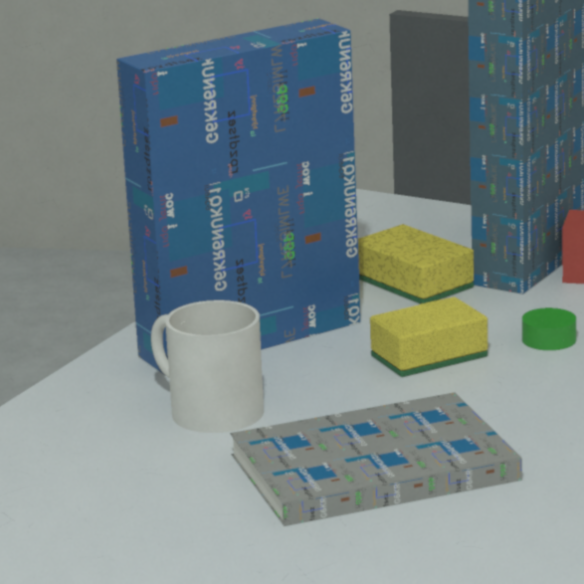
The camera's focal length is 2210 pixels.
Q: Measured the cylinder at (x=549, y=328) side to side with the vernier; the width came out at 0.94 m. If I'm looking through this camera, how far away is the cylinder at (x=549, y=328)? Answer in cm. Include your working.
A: 0.94 m can't be right, so I'll go by the picture.
Actual span ~ 4.9 cm
Opposite edges: (521, 329), (576, 329)
Apparent span = 576 - 521 = 55 px
Distance = focal length * actual span / apparent span = 2210 * 4.9 / 55 = 196.9 cm
